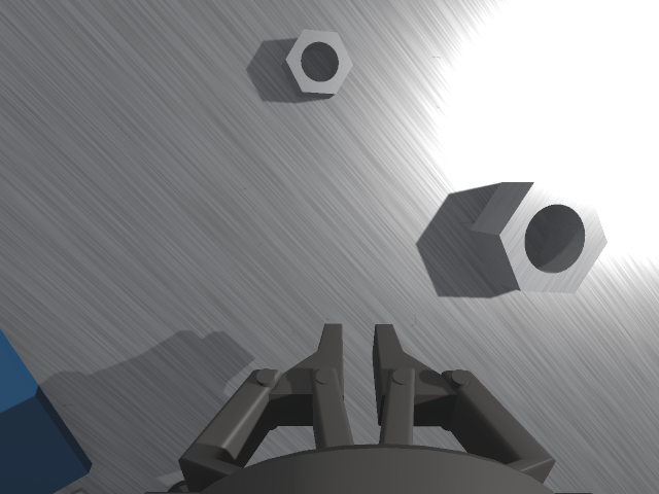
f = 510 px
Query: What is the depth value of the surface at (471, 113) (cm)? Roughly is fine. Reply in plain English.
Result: The depth of the surface at (471, 113) is 19 cm.
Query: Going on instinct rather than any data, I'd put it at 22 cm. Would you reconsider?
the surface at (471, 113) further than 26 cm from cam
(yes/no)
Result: no
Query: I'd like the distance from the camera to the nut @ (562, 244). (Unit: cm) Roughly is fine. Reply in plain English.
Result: The depth of the nut @ (562, 244) is 19 cm.
